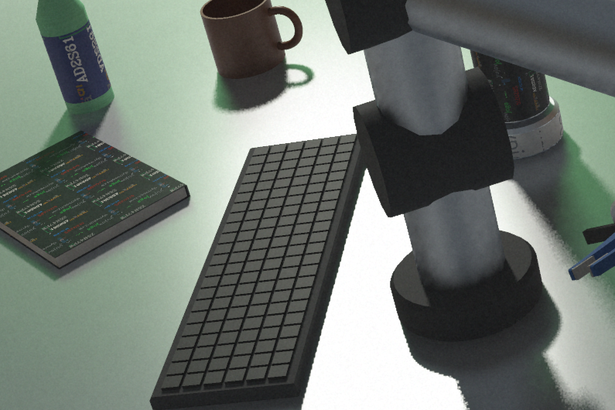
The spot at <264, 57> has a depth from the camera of 1.94 metres.
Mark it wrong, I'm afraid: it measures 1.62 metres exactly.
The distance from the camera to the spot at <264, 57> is 1.62 metres.
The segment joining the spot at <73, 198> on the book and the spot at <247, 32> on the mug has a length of 0.26 metres.
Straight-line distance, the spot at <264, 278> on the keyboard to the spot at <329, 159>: 0.18 metres.
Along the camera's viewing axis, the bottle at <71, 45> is 1.61 metres out.
